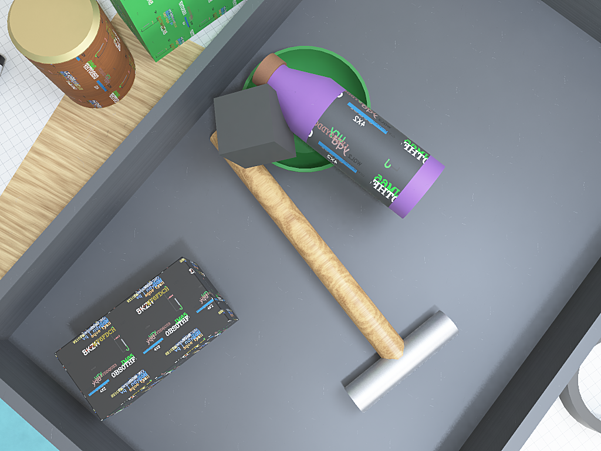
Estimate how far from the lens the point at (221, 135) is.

46 cm.

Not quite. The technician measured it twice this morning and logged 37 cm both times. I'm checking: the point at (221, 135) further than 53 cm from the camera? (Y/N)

N.

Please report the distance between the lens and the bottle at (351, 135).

That's 36 cm.

